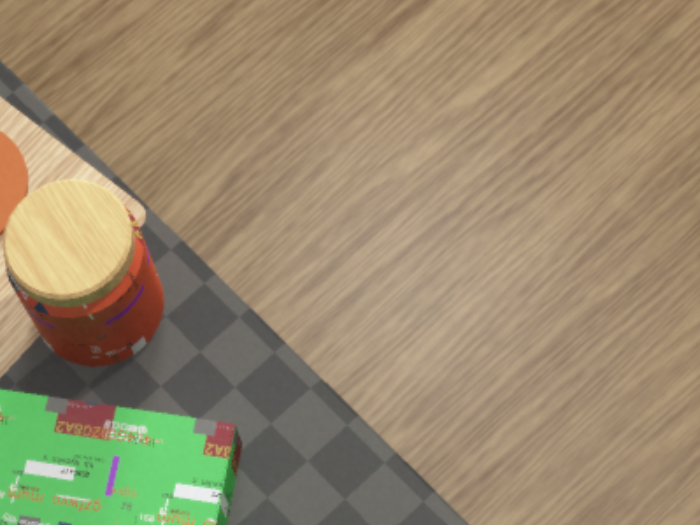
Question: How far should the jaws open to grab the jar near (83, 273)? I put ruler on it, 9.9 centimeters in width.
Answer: 9.9 centimeters.

